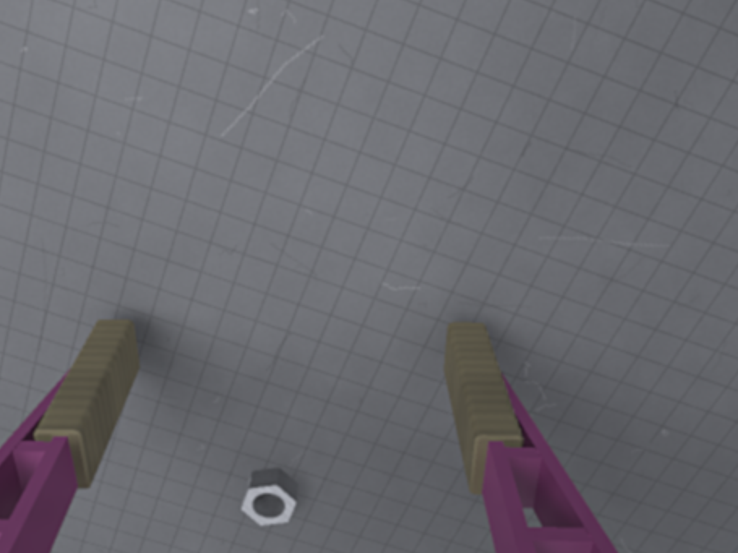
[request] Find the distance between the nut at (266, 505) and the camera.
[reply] 196 mm
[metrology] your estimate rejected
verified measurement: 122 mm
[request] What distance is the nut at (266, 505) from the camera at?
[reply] 122 mm
